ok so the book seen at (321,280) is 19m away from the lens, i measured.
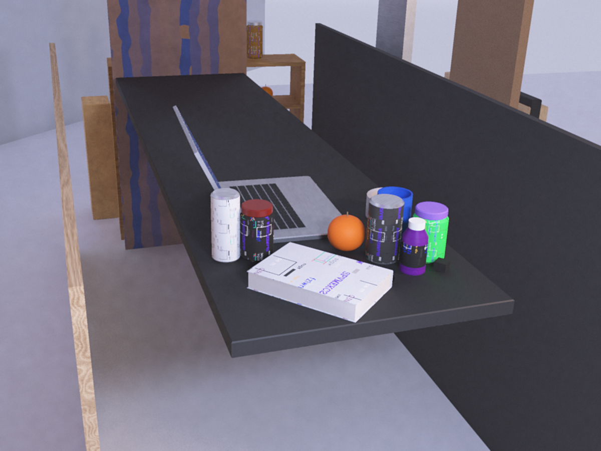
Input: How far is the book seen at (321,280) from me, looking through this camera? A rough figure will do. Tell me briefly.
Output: I think there's been a mix-up: it looks like 1.2m, not 19m.
